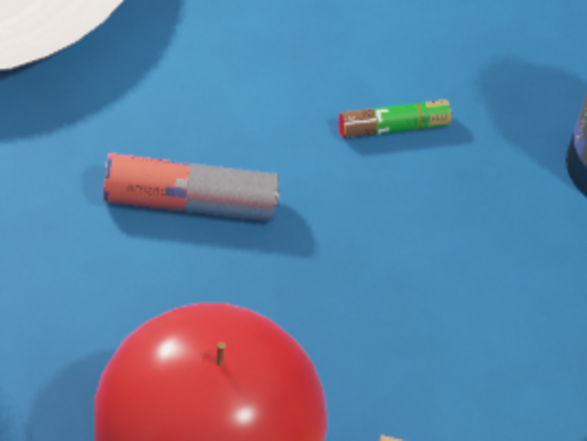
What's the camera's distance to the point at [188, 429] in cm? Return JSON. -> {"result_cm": 69.6}
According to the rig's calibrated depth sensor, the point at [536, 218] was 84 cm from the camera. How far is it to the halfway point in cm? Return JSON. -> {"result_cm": 42}
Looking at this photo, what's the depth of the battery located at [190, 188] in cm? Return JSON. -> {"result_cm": 81}
